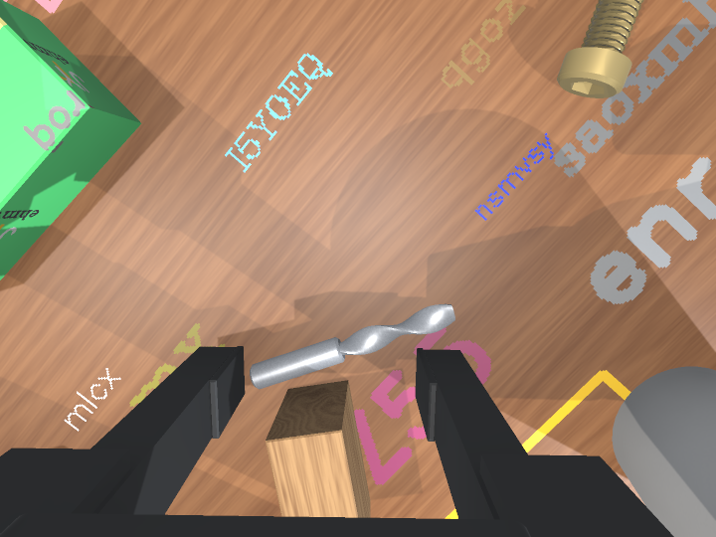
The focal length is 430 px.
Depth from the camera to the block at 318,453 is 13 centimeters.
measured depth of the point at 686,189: 15 centimeters.
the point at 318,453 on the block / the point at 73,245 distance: 12 centimeters.
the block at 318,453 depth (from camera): 13 centimeters.
